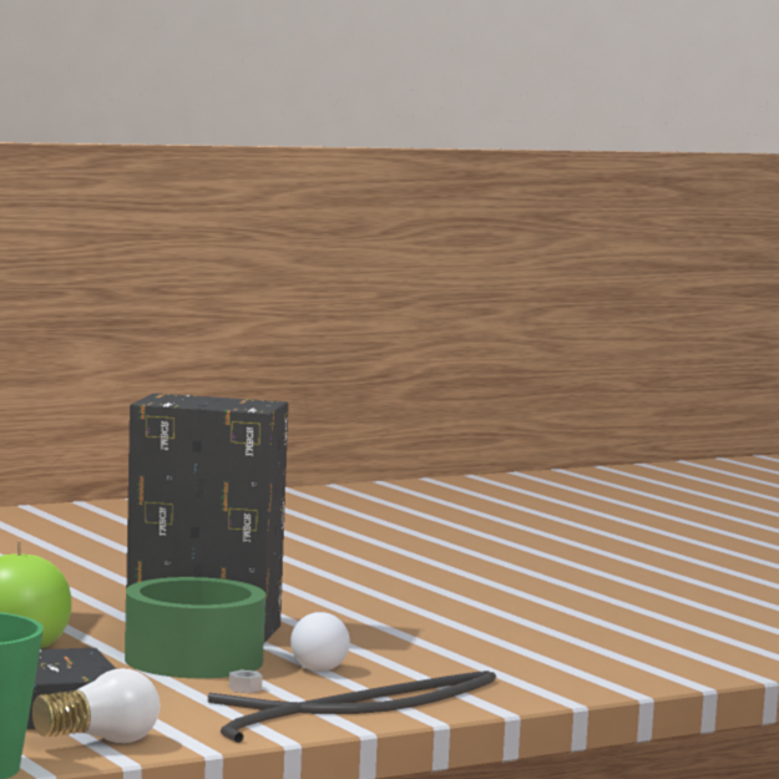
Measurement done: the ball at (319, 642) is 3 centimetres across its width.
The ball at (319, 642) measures 3 centimetres across.
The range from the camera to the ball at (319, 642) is 122 centimetres.
